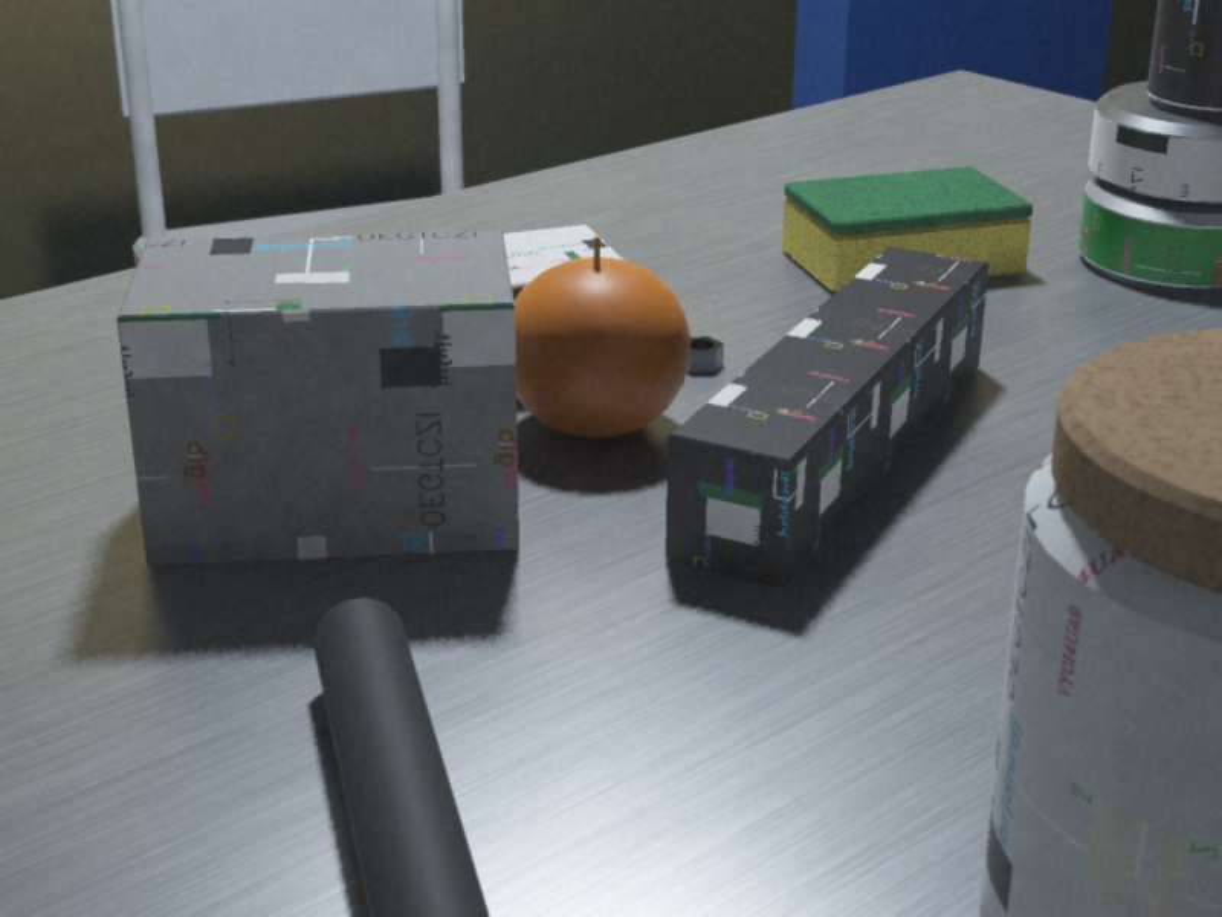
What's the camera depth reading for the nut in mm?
About 692 millimetres.
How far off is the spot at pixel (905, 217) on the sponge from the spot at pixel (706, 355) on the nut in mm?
About 129 millimetres.
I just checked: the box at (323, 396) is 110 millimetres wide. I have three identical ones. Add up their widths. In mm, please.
330 millimetres.
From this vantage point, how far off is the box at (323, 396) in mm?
About 524 millimetres.
